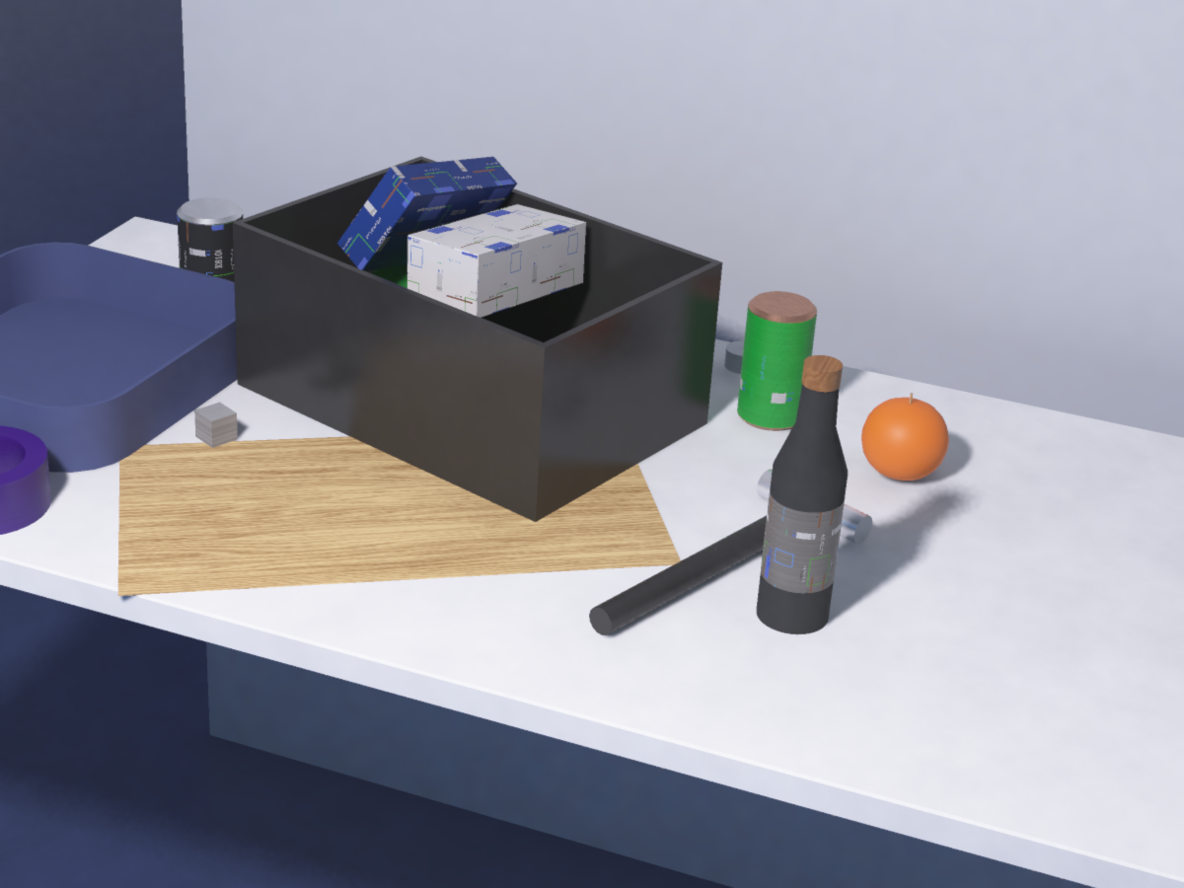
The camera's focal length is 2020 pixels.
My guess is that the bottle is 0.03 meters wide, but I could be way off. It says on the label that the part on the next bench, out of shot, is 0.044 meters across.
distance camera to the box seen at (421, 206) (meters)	1.89
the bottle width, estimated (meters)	0.06
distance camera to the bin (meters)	2.03
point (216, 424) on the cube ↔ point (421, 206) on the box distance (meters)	0.28
